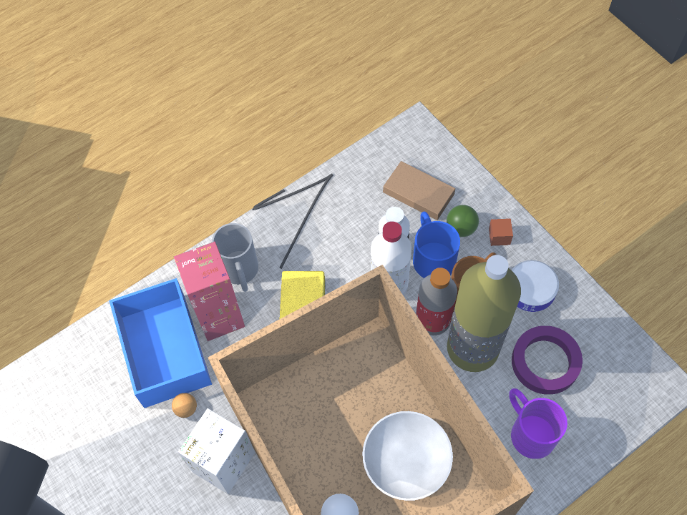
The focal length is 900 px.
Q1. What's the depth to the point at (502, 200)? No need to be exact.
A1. Seen from the camera, the point at (502, 200) lies at a depth of 5 feet.

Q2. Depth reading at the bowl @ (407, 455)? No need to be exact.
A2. The range from the camera to the bowl @ (407, 455) is 5 feet.

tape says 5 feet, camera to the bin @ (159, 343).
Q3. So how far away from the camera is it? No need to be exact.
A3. The distance from the camera to the bin @ (159, 343) is 5 feet.

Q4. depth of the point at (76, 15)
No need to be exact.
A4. The range from the camera to the point at (76, 15) is 9 feet.

